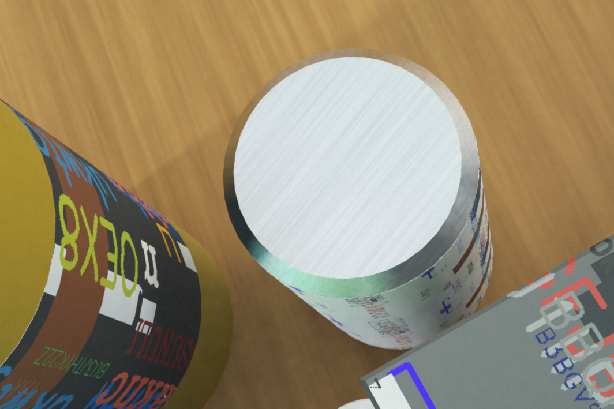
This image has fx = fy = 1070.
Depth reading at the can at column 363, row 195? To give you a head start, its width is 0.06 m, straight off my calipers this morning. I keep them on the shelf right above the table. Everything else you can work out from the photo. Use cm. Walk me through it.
True size = 6.0 cm (given)
Endpoints: (230, 221), (482, 182)
Size in the image = sqrt((482 - 230)^2 + (221 - 182)^2) = 255 px
Distance = focal length * true size / size in the image = 1070 * 6.0 / 255 = 25.2 cm
